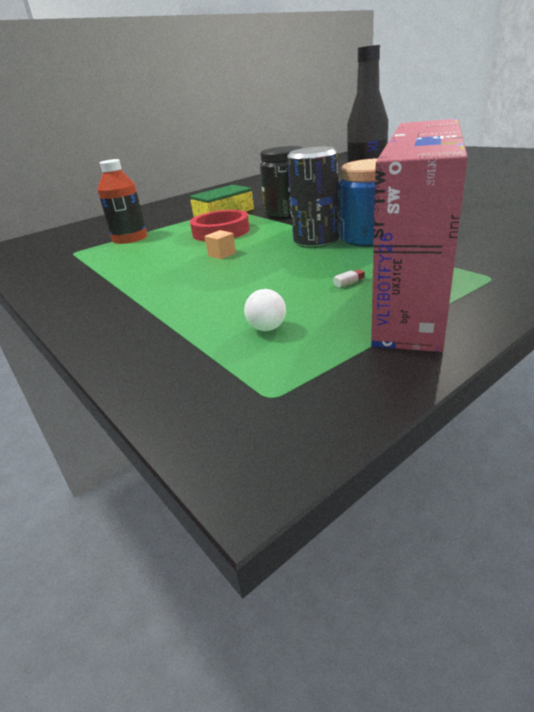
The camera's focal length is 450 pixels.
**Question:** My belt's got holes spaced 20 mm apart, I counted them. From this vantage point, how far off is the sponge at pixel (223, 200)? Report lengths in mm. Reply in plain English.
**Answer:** Relative to the camera, the sponge at pixel (223, 200) sits at a depth of 792 mm.

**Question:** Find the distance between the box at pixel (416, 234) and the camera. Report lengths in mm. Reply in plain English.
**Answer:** The z-distance from the camera to the box at pixel (416, 234) is 327 mm.

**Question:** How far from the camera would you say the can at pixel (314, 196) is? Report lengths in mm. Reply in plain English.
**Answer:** The camera is separated from the can at pixel (314, 196) by 582 mm.

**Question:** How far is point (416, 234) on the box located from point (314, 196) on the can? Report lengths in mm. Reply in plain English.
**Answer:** The vector from point (416, 234) on the box to point (314, 196) on the can has a length of 286 mm.

